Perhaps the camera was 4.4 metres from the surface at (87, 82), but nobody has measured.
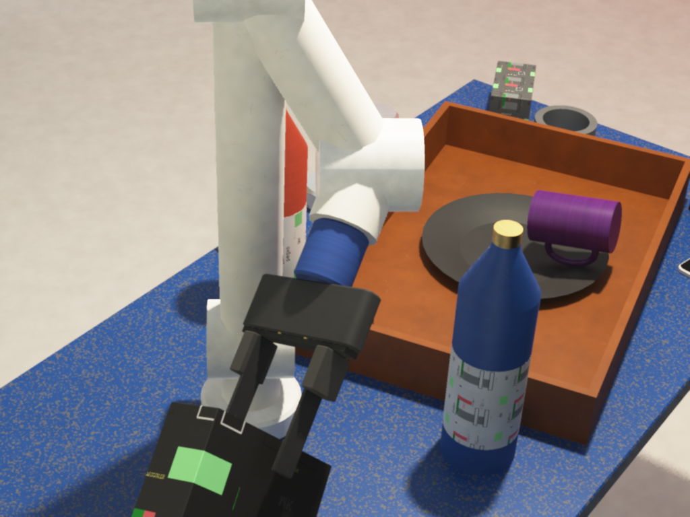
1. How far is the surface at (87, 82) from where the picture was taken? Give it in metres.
Looks like 3.92 metres.
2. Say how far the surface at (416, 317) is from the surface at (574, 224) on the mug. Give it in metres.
approx 0.25 metres
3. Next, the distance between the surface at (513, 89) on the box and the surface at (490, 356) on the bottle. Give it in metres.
They're about 0.83 metres apart.
